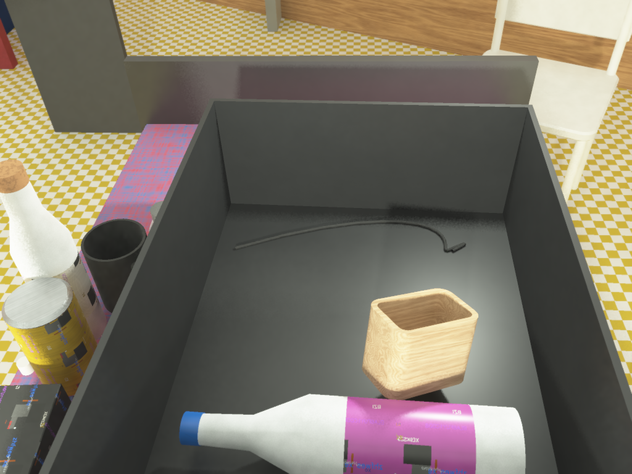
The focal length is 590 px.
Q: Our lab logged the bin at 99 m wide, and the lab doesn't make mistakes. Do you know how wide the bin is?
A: It looks closer to 99mm, so I'd double-check that 99 m.
